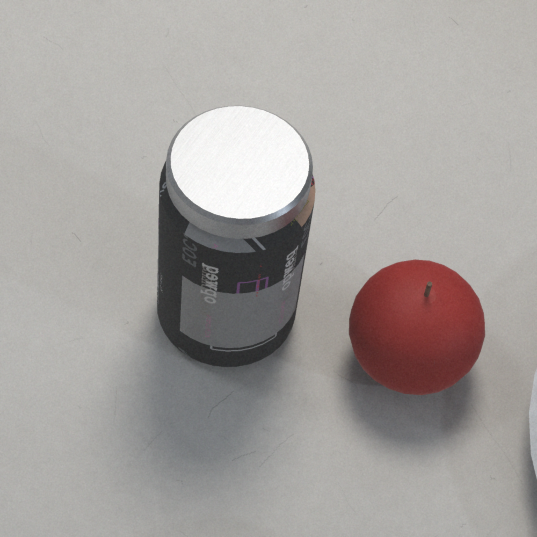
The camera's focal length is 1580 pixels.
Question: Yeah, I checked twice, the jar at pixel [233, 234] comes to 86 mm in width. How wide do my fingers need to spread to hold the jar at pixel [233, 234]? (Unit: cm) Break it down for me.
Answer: Actual size ≈ 8.6 cm, as given
Answer: 8.6 cm
